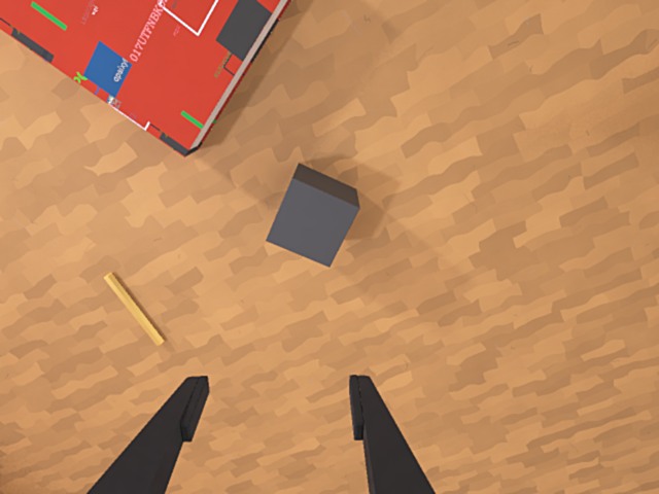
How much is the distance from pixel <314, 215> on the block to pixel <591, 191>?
0.221 m
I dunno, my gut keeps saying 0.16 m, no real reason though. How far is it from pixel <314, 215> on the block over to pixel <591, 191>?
0.221 m
